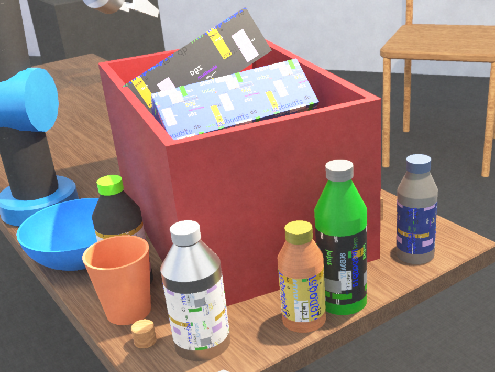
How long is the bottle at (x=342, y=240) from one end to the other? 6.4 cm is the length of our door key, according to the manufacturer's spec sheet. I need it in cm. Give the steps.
Distance from the camera ≈ 75.8 cm
Edges: (338, 159), (343, 314)
Size in pixels = sqrt((343 - 338)^2 + (314 - 159)^2) = 155 px
Focal length ≈ 670 px
Actual size = distance from the camera * size in pixels / focal length = 75.8 * 155 / 670 = 17.5 cm
